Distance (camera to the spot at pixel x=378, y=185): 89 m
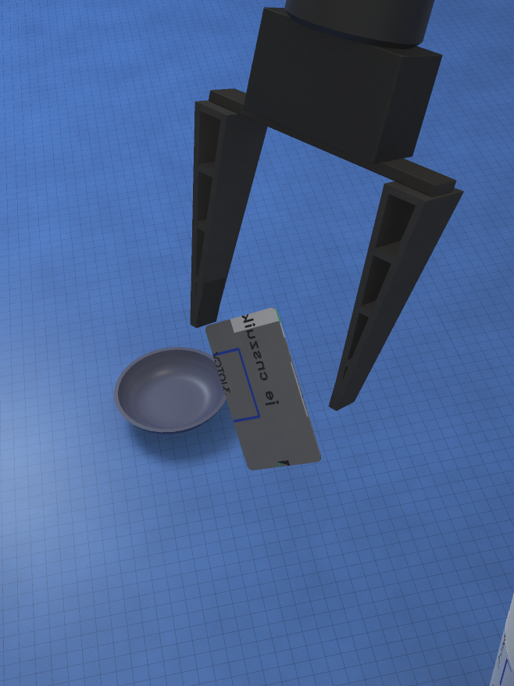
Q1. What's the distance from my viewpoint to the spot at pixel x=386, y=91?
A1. 41.1 centimetres.

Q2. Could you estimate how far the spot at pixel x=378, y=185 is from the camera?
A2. That 89 m doesn't fit this picture. I'd estimate 89 centimetres.

